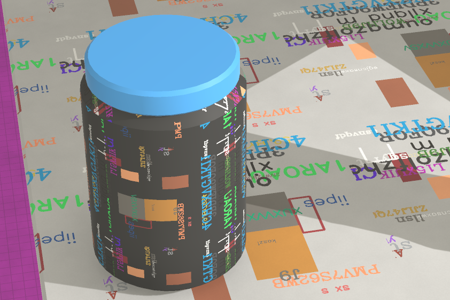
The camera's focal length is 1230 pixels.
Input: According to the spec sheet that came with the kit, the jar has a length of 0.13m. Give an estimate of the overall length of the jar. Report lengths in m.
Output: 0.13m
